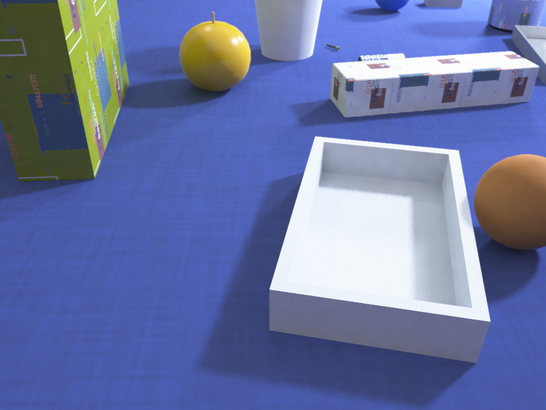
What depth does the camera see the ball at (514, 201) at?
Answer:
Approximately 0.295 m
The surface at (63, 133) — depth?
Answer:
Approximately 0.368 m
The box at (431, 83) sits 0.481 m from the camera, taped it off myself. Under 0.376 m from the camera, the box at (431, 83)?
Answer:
Nope
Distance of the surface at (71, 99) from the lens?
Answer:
Approximately 0.355 m
